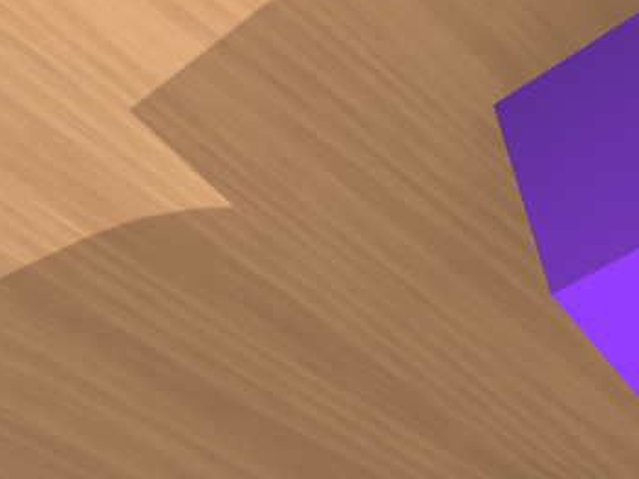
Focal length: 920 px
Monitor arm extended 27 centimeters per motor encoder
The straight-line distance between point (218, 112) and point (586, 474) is 9 centimeters.
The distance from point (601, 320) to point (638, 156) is 1.6 centimeters.
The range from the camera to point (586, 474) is 15.1 centimeters.
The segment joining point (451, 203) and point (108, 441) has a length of 6.8 centimeters.
